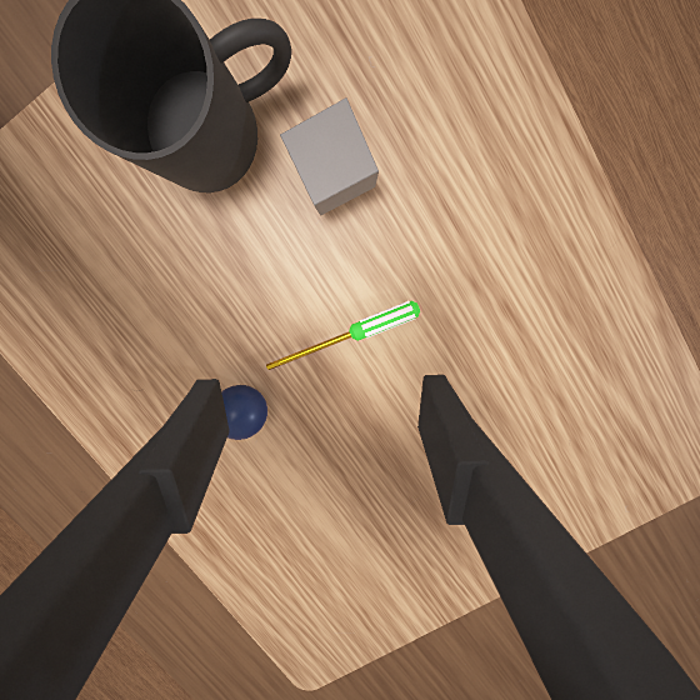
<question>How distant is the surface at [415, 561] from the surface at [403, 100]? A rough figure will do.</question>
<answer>~36 centimetres.</answer>
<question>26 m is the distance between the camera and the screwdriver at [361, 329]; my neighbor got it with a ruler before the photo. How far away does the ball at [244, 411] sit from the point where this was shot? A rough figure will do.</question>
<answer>~25 centimetres.</answer>
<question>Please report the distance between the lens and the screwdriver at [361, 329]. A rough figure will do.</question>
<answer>That 26 m doesn't fit this picture. I'd estimate 26 centimetres.</answer>
